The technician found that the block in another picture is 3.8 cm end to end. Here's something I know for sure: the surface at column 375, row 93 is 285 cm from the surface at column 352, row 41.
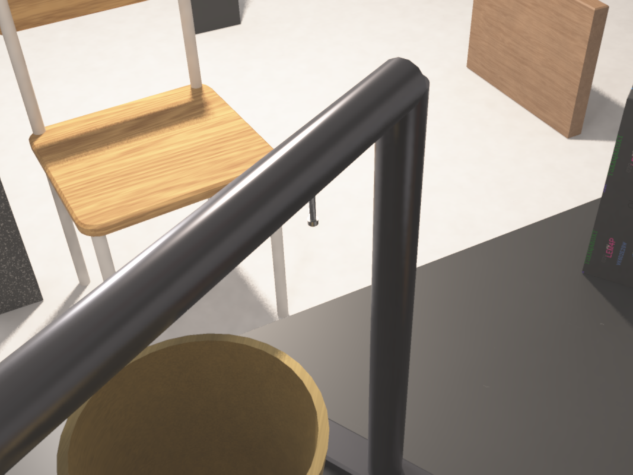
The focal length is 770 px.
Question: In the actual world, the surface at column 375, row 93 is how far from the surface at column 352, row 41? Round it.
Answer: 285 cm, going by the figure you gave.

